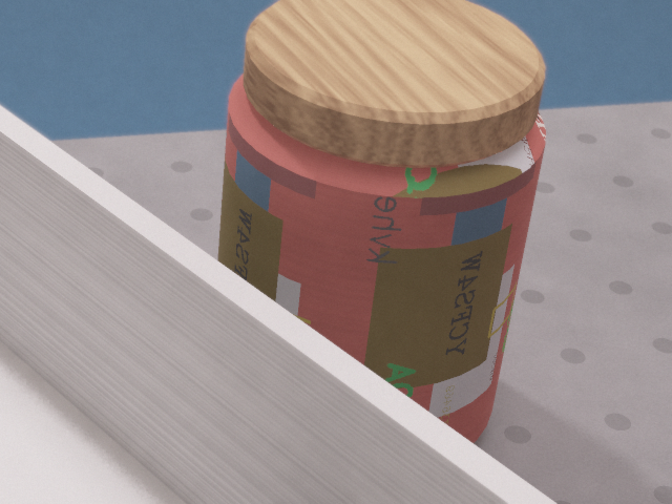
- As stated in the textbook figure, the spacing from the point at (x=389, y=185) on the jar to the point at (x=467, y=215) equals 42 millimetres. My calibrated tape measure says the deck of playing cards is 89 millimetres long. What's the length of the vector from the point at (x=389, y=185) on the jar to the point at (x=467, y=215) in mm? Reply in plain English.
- Based on your figure, 42 millimetres.
